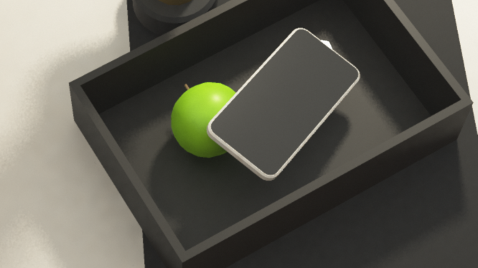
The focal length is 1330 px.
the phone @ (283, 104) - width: 7.6 centimetres
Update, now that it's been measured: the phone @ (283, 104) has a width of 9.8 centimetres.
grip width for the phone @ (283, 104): 9.8 centimetres
